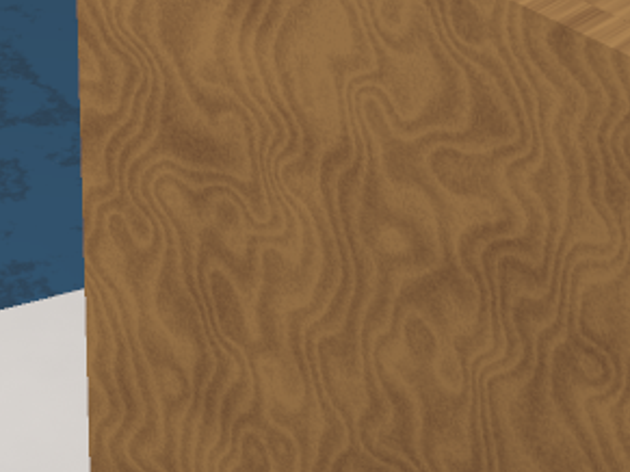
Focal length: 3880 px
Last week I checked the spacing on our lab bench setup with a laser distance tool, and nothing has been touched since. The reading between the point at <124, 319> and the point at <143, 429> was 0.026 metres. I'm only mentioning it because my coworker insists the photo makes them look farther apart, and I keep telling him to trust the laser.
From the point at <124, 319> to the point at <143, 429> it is 0.026 metres.
